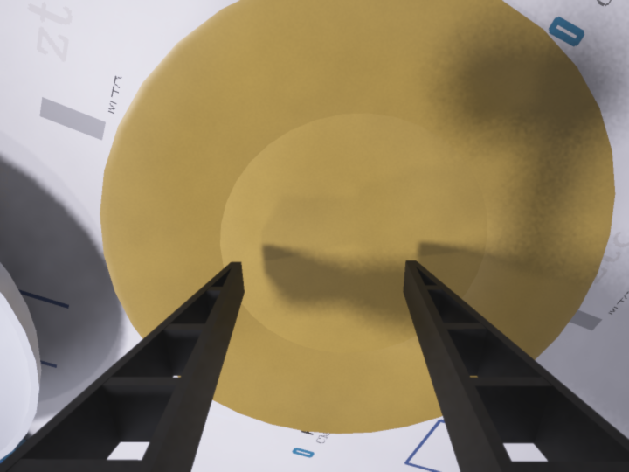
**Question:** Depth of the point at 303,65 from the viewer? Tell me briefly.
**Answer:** Approximately 0.13 meters.

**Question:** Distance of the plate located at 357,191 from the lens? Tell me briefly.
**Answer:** It's roughly 0.156 meters from the lens.

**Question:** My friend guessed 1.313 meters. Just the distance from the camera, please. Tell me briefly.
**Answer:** Approximately 0.156 meters.

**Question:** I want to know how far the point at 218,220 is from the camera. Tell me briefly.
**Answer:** The point at 218,220 sits about 0.16 meters away.

